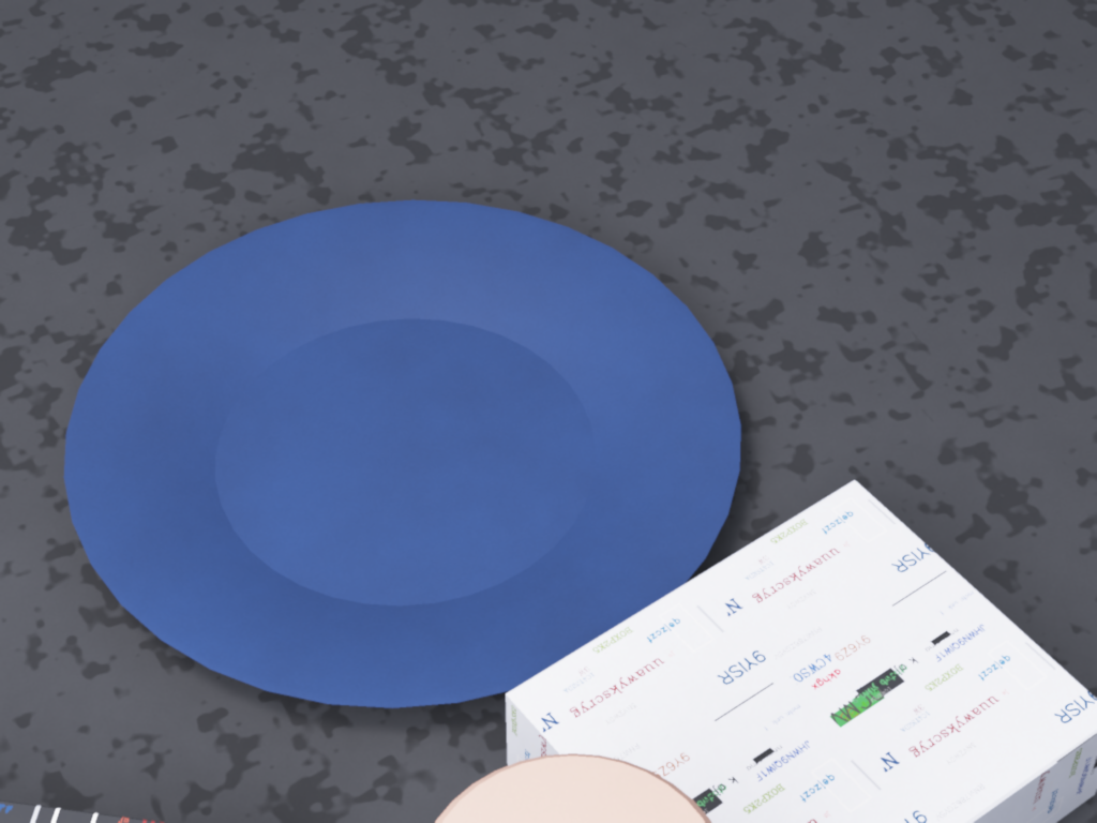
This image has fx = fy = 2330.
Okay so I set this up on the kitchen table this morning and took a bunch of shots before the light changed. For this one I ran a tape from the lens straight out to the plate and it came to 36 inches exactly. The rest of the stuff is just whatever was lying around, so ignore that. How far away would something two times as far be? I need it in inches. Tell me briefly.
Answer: That would be 72 inches.
